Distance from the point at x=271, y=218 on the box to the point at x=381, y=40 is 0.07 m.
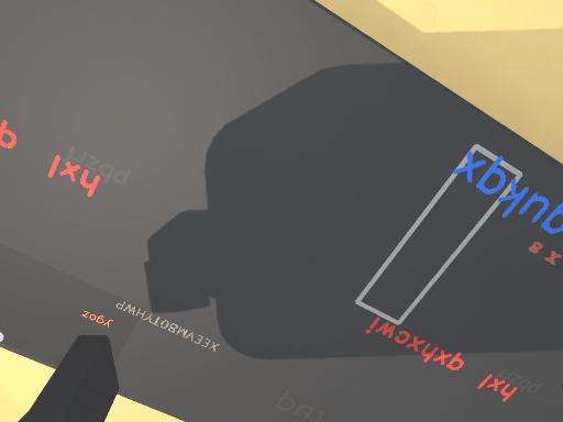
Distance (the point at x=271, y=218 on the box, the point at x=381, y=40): 0.07 m
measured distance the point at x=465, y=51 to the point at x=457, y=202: 0.05 m
